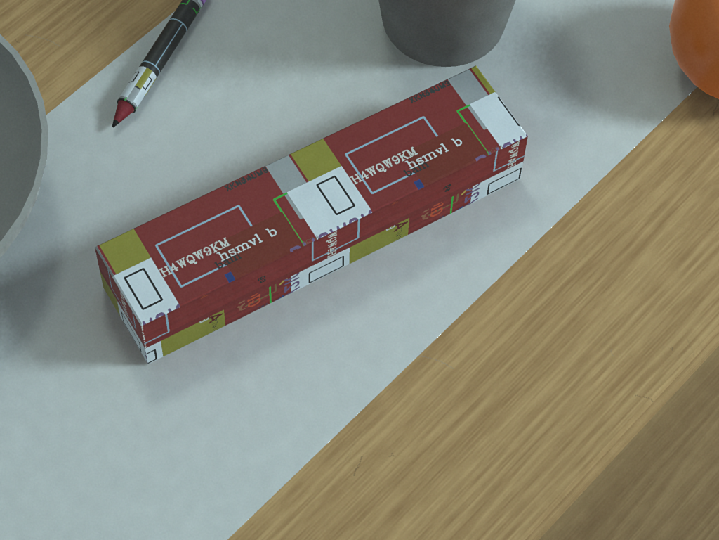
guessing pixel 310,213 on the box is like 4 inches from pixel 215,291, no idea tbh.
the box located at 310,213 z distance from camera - 34 inches
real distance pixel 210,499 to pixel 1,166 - 8 inches
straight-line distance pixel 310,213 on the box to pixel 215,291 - 2 inches
